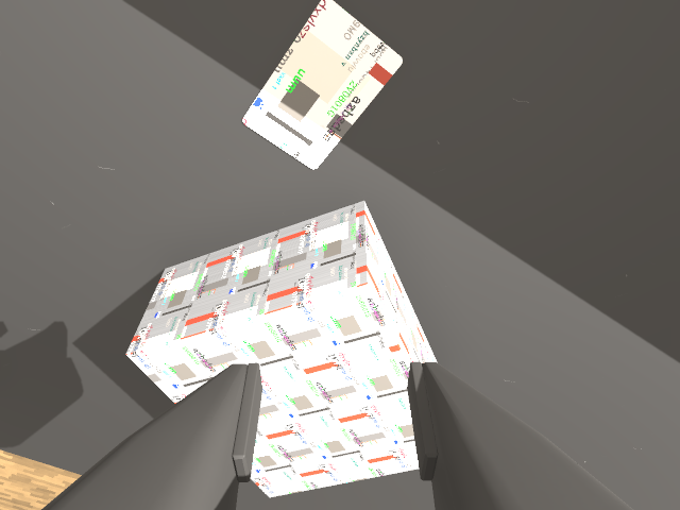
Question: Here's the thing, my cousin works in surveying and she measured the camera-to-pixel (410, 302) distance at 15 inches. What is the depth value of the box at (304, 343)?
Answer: That's 11 inches.

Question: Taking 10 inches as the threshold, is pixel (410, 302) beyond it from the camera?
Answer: yes

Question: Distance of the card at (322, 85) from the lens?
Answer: 11 inches from the camera.

